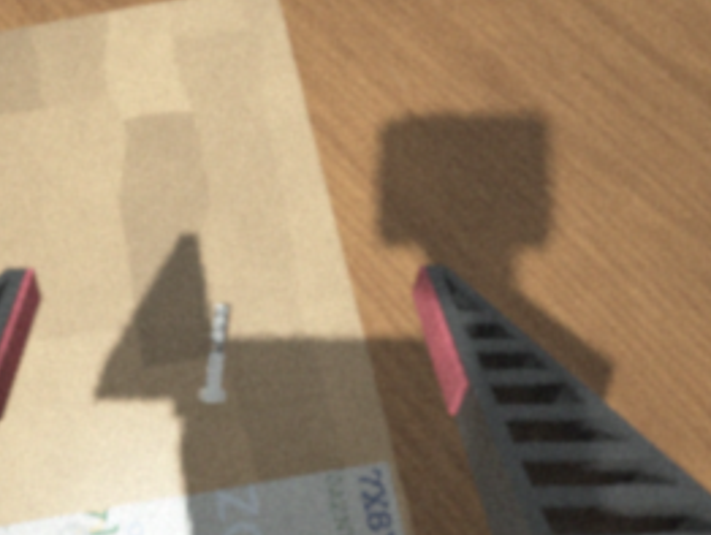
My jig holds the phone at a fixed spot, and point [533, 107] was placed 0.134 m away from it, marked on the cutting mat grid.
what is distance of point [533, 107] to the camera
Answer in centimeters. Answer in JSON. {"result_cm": 13.4}
